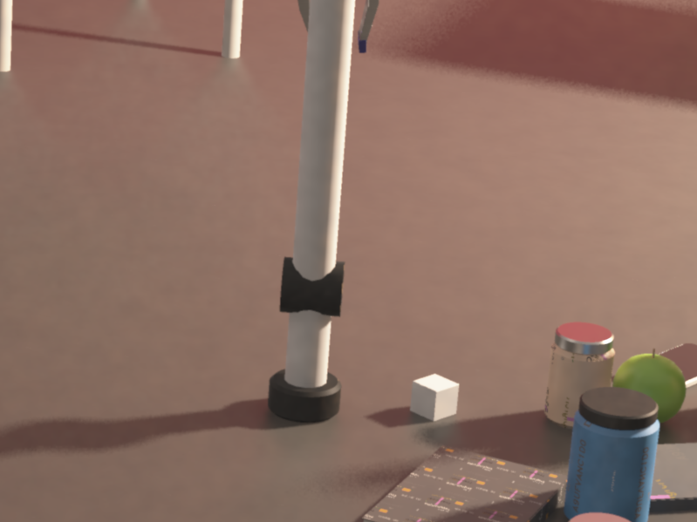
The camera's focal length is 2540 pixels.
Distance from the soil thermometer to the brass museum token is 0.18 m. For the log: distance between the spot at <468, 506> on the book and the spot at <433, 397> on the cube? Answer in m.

The straight-line distance between the spot at <468, 506> on the book and the spot at <433, 397> on the cube is 0.25 m.

